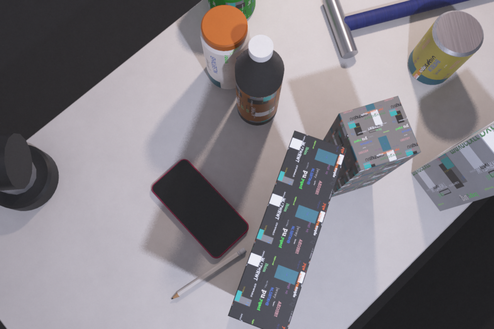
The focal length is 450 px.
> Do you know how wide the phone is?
approximately 7.3 centimeters
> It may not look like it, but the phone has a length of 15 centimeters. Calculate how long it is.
15 centimeters
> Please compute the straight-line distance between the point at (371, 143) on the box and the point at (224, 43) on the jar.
approximately 23.5 centimeters
